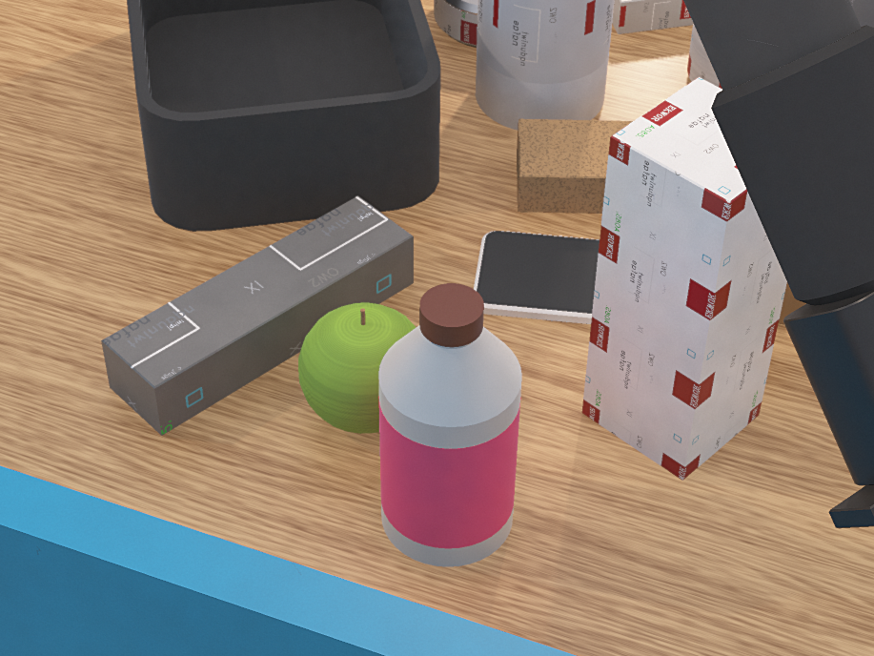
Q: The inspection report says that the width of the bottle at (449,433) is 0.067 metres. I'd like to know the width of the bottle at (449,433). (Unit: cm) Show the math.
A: Real span = 6.7 cm (from the question)
No estimate is needed, so the answer is 6.7 cm.
